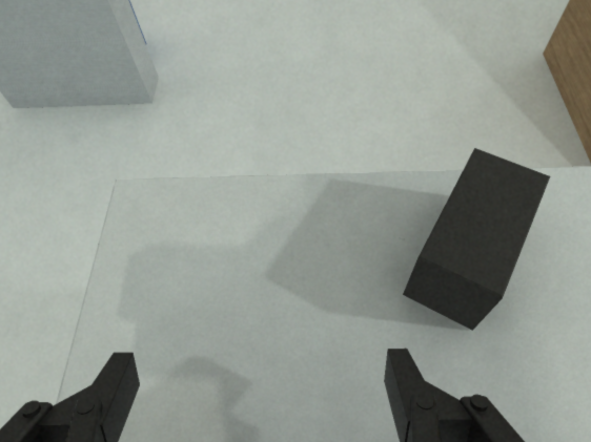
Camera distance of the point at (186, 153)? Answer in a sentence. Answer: The camera is separated from the point at (186, 153) by 55.9 inches.
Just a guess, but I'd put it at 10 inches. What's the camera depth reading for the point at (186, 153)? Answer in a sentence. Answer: The depth of the point at (186, 153) is 55.9 inches.
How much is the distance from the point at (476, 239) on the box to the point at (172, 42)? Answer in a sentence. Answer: The segment joining the point at (476, 239) on the box and the point at (172, 42) has a length of 69.7 inches.
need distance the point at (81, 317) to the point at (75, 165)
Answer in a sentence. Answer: Taking depth into account, the point at (81, 317) and the point at (75, 165) are 53.9 inches apart.
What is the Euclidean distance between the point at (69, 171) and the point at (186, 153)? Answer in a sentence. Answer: In the real scene, the point at (69, 171) and the point at (186, 153) are separated by 14.6 inches, point to point.
